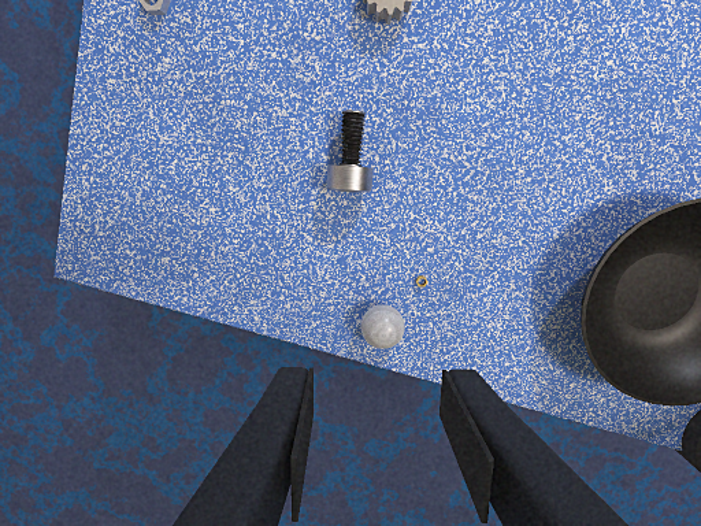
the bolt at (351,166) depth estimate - 30.2 centimeters.
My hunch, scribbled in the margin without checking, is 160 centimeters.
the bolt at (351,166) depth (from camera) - 30.2 centimeters.
